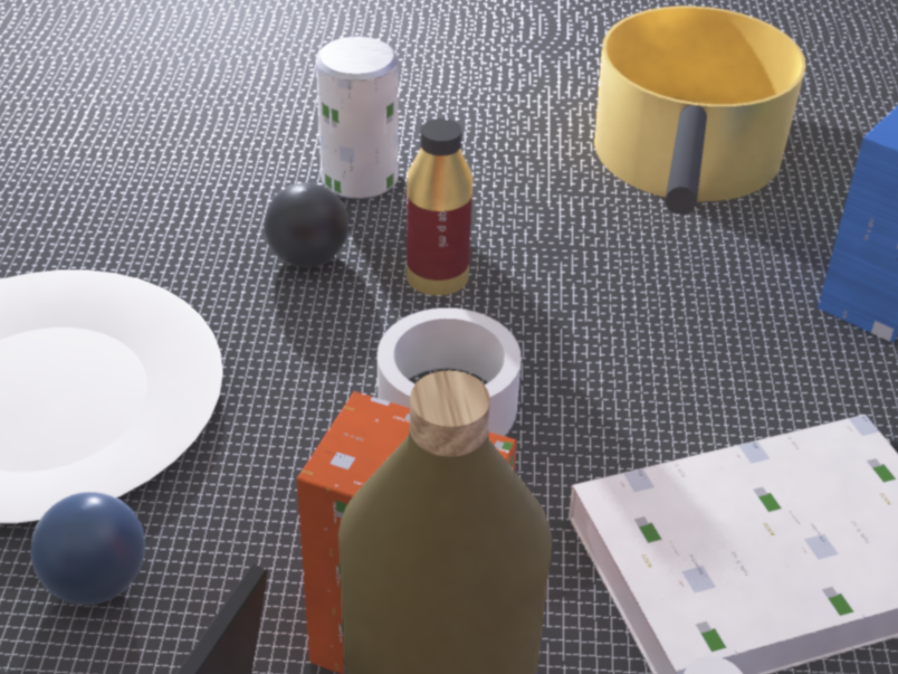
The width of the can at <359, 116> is 6.5 cm.
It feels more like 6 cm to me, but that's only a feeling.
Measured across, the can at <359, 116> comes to 6.5 cm.
